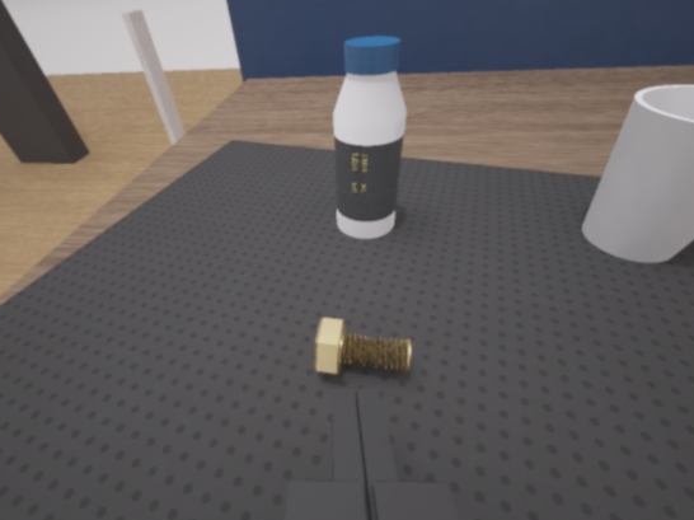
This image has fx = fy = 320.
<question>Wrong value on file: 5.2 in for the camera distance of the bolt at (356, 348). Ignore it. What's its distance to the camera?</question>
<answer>5.9 in</answer>
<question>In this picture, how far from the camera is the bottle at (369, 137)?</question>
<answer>7.6 in</answer>
